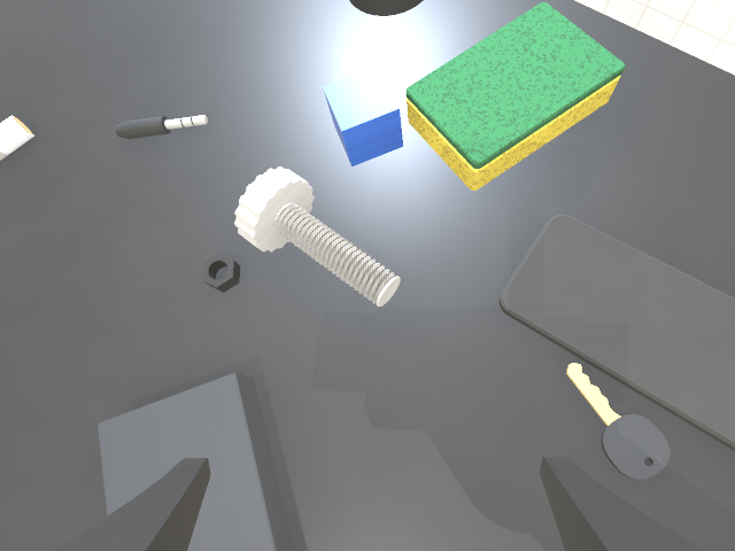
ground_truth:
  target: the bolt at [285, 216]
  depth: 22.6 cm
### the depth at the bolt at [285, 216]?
22.6 cm

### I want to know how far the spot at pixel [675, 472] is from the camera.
~19.1 cm

